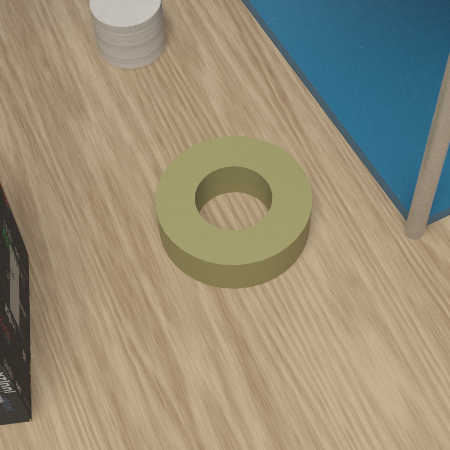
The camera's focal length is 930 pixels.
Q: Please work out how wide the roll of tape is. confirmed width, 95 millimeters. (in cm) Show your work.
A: Actual span ~ 9.5 cm (given)
So the width is 9.5 cm.
